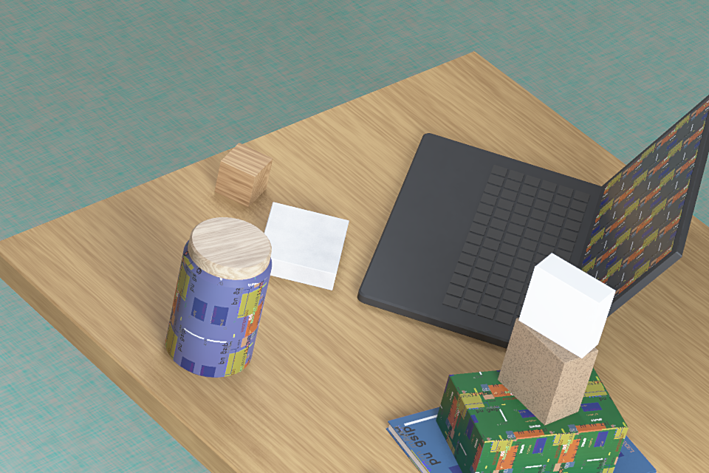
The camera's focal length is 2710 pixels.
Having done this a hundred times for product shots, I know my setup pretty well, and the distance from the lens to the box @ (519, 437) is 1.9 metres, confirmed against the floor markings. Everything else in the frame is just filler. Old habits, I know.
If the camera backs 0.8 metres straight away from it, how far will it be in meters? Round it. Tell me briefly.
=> Going by the figure you gave, it's 2.7 metres.
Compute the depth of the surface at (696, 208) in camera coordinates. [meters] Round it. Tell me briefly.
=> That's 3 metres.
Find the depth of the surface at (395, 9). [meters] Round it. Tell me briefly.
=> Depth: 3.2 metres.
